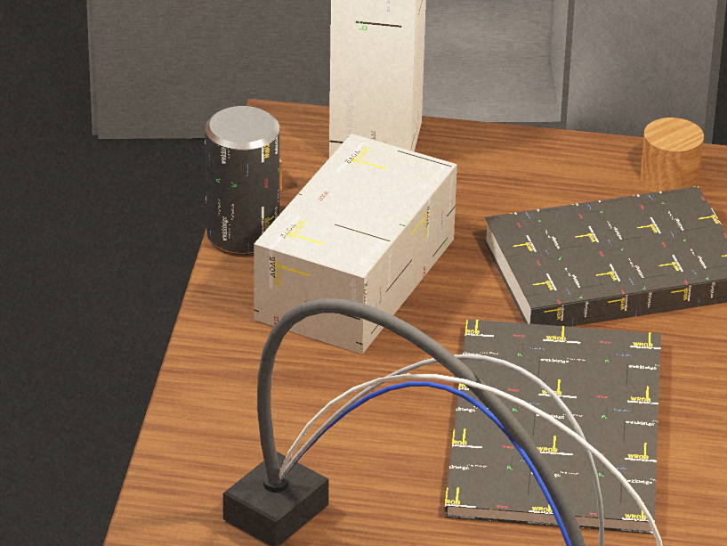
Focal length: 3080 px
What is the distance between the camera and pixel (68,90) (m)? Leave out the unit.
4.32
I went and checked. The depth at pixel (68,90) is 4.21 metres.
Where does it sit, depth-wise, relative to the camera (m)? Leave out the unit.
4.21
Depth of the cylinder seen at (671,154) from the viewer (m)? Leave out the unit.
2.76
